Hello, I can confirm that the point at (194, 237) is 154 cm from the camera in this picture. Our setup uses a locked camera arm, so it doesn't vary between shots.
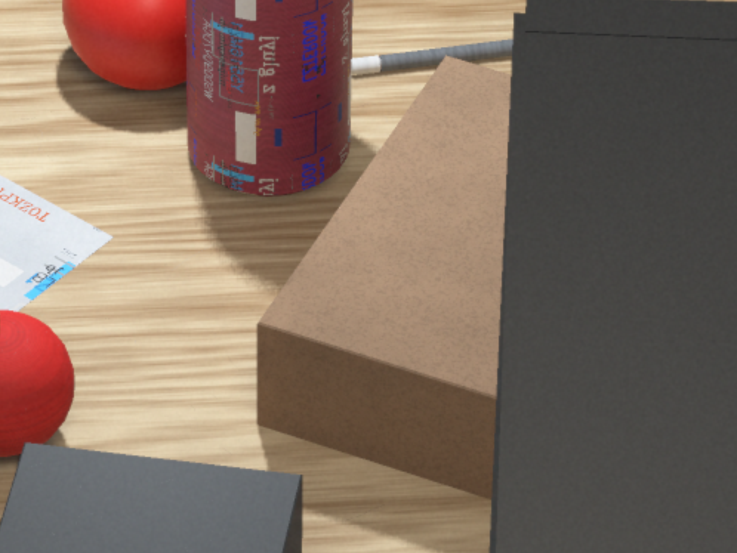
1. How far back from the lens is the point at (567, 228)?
97 cm
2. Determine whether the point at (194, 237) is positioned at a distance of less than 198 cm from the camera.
yep
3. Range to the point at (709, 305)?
95 cm
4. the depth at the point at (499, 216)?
148 cm
